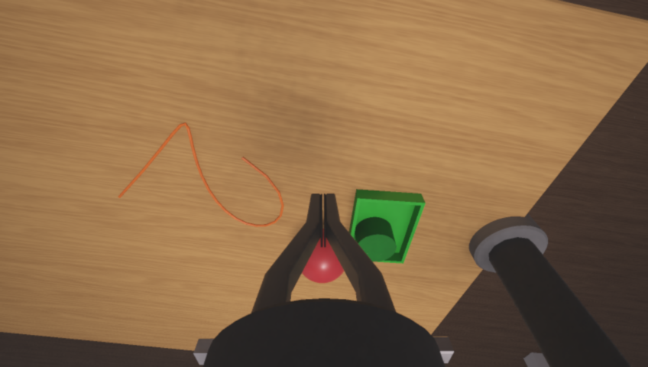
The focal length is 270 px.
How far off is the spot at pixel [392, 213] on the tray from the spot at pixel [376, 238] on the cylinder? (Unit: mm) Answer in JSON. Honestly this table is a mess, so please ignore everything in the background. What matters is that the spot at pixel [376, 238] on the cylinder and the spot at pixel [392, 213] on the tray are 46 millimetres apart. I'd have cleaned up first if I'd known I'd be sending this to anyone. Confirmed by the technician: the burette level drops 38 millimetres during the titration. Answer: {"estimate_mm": 46}
